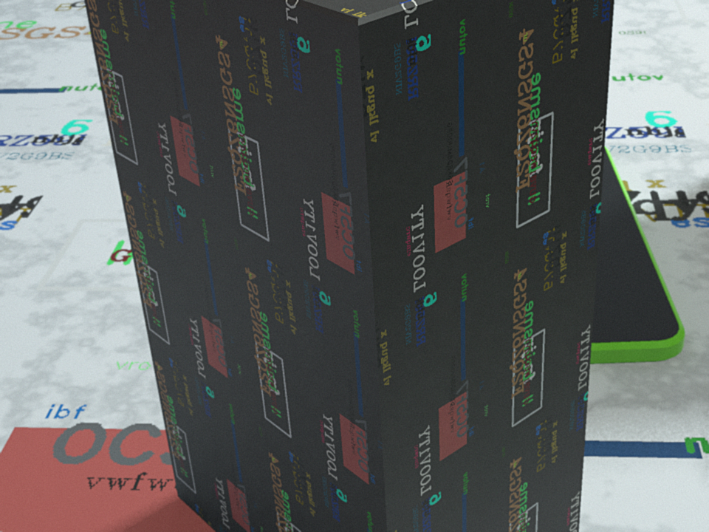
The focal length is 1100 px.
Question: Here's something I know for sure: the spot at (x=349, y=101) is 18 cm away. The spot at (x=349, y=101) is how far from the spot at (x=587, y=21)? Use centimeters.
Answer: ~5.6 cm

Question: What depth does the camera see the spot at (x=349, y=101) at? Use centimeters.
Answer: 18 cm

